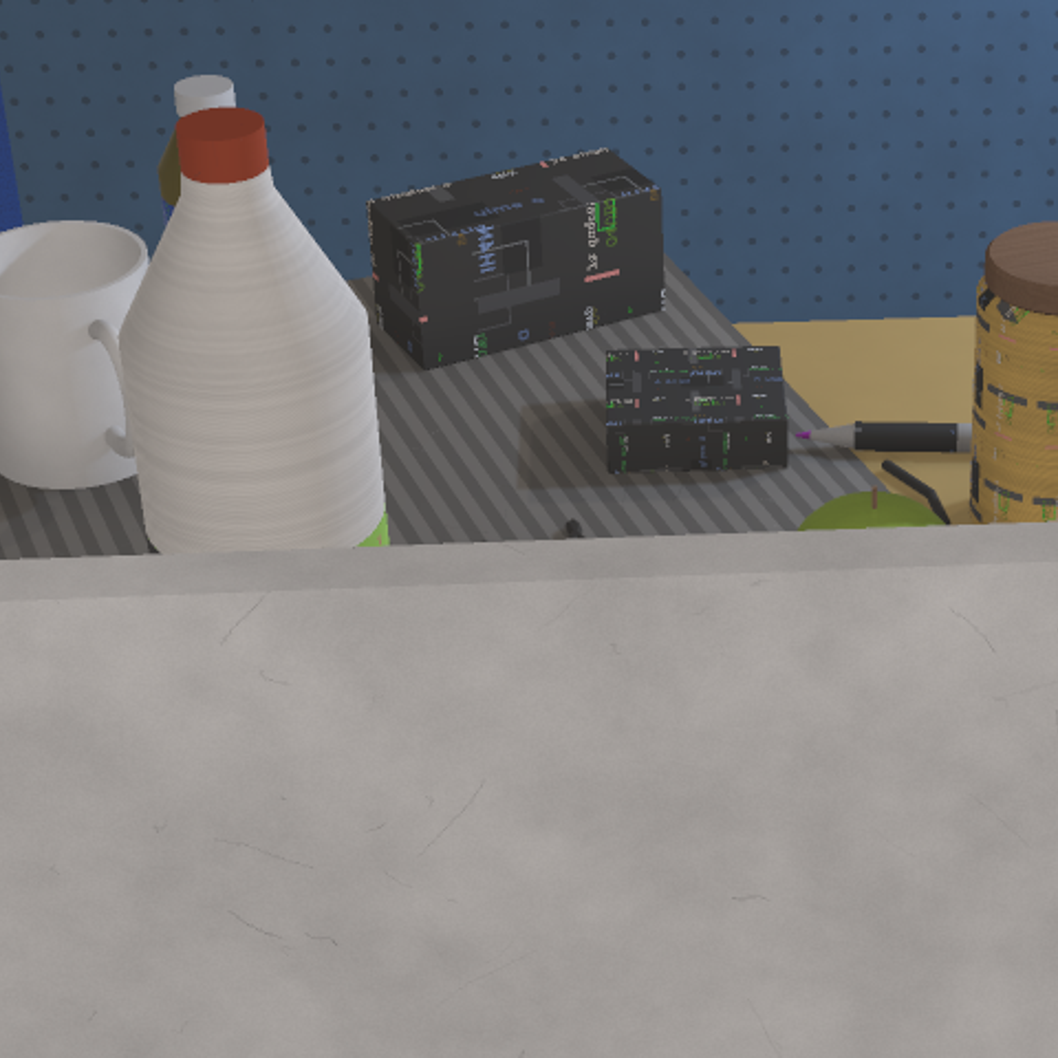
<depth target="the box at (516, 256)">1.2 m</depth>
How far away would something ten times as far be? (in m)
12 m
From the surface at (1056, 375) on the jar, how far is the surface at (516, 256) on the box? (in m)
About 0.29 m
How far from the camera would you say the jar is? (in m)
About 1.03 m
